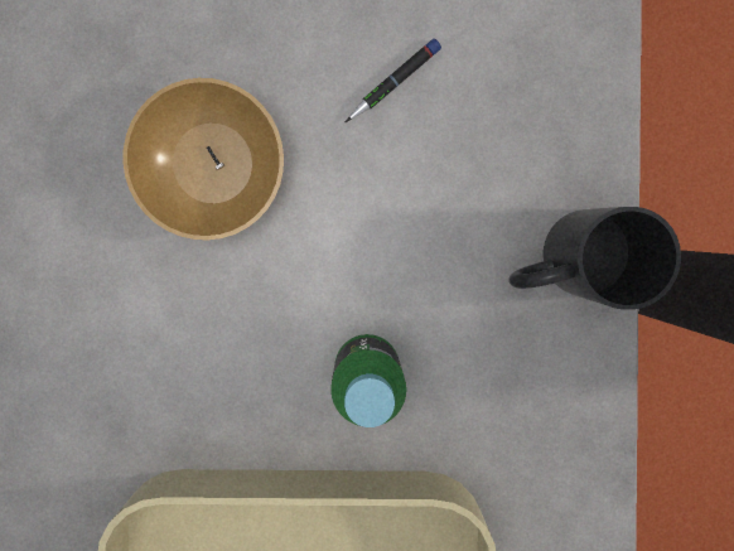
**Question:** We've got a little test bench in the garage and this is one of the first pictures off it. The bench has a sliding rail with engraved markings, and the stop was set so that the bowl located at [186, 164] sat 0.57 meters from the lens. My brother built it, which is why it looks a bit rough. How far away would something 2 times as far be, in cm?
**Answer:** 114 centimetres.

